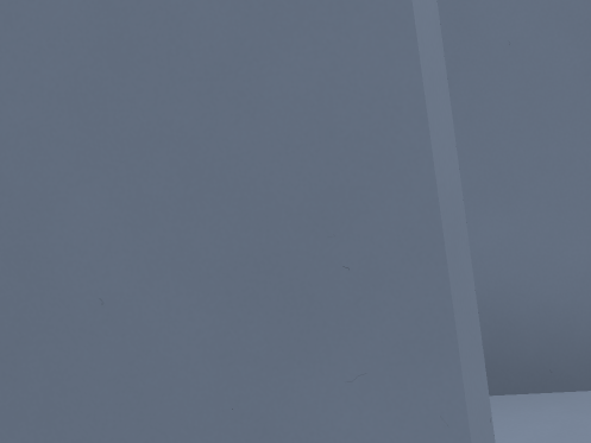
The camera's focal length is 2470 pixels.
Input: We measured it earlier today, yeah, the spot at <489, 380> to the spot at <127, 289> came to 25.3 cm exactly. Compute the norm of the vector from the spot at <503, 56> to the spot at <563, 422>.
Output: 8.5 cm.
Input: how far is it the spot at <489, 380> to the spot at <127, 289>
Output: 25.3 cm.
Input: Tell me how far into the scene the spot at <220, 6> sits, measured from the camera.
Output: 33.4 cm.
